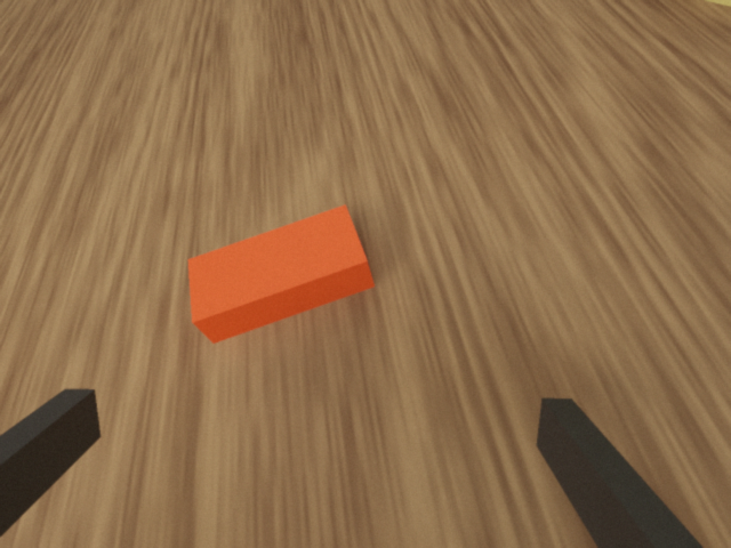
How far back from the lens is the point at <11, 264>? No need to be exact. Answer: It's 18 cm away.
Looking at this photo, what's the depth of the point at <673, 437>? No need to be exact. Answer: 11 cm or so.
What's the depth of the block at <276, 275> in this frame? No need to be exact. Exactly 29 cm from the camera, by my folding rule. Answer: It's 29 cm, as stated.
